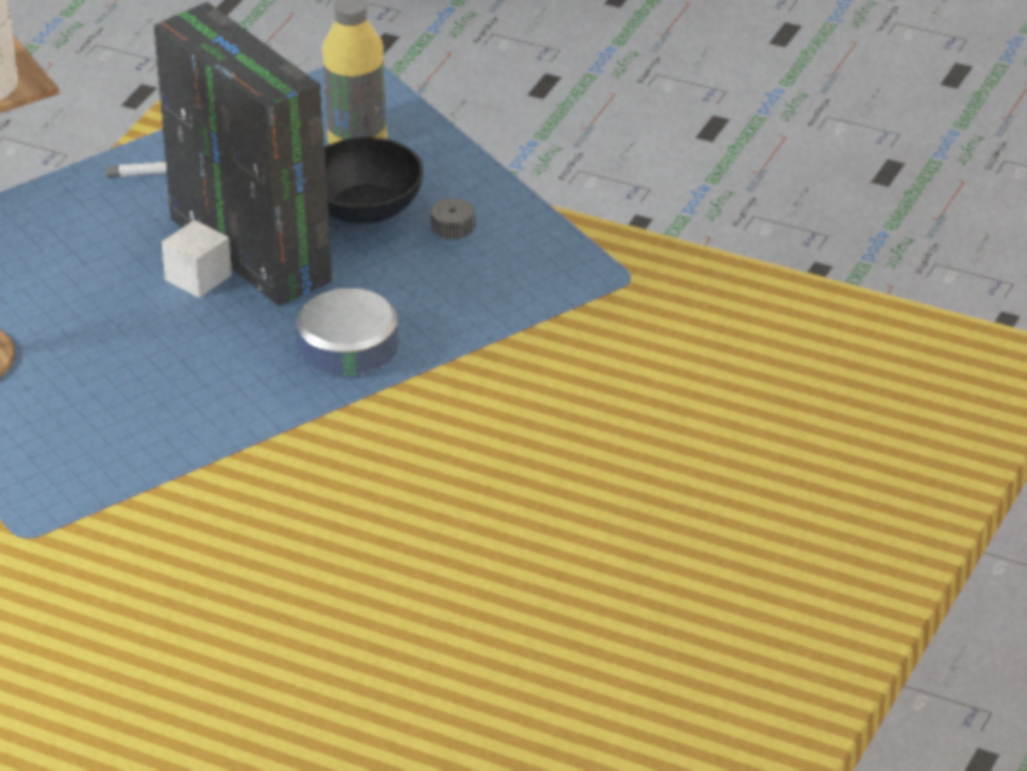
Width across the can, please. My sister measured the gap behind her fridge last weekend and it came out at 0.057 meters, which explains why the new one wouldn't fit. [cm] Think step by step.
Distance ~ 333.7 cm
Edge pixels: (298, 332), (396, 332)
Size in the image = 396 - 298 = 98 px
Focal length ~ 3990 px
True size = distance * size in the image / focal length = 333.7 * 98 / 3990 = 8.2 cm
